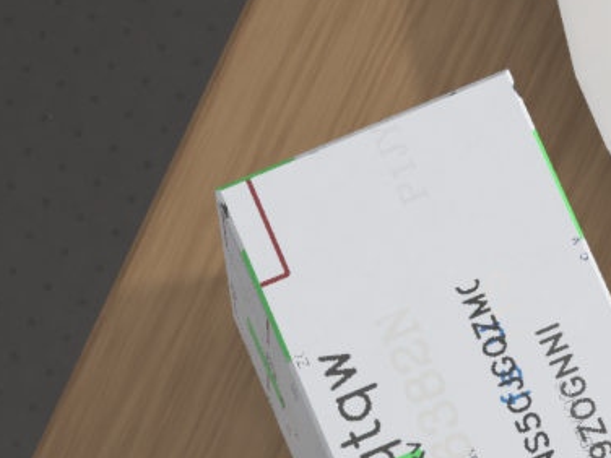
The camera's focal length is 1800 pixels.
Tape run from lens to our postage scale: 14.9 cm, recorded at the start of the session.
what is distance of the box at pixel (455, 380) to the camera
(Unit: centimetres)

30.7 cm

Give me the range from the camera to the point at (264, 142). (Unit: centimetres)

48.6 cm

